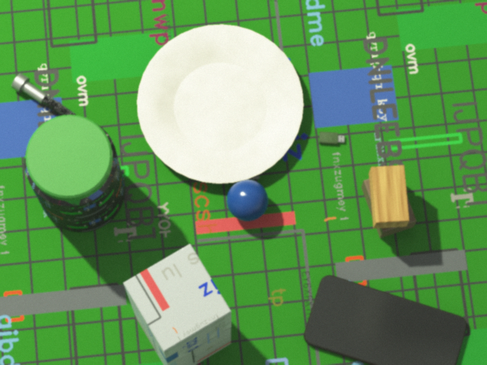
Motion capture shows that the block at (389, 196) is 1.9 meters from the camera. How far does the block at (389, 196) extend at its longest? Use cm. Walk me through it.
Depth = 190.0 cm (your figure)
Edges: (386, 166), (391, 227)
Span in pixels = √((391 − 386)² + (227 − 166)²) = 61 px
Focal length ≈ 1510 px
Physical span = depth × span in pixels ÷ focal length = 190.0 × 61 ÷ 1510 = 7.7 cm
